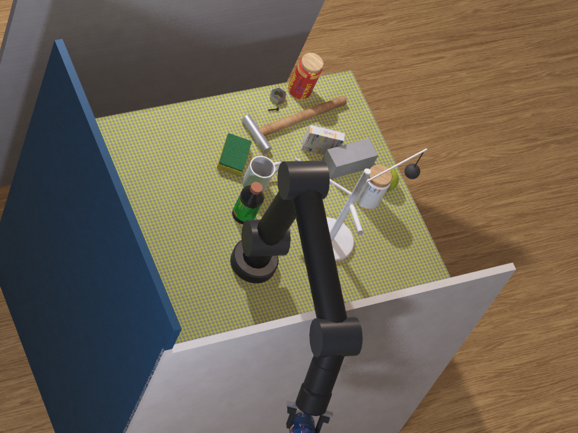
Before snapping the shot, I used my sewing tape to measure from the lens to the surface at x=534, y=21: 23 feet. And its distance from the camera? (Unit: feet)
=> 23 feet.
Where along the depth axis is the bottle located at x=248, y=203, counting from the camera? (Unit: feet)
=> 17.6 feet.
